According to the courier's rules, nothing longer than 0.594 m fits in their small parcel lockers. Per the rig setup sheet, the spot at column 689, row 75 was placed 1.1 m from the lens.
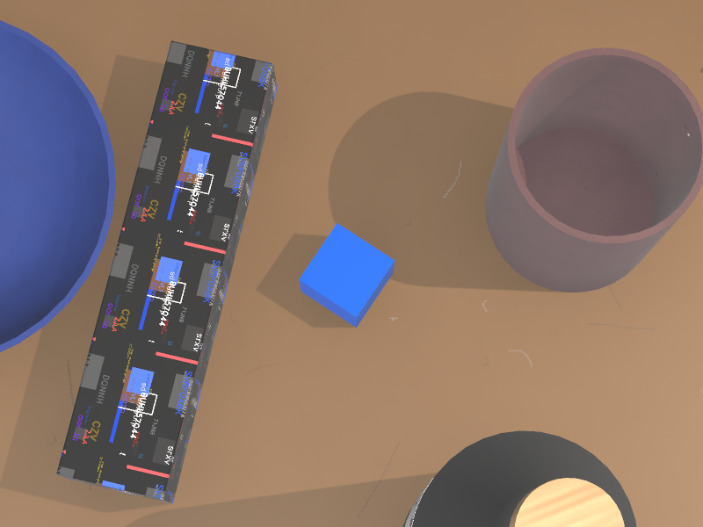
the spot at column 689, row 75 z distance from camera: 1.1 m
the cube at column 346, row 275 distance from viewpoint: 1.031 m
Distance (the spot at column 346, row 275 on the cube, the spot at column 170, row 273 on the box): 0.109 m
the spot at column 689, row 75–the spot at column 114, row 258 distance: 0.395 m
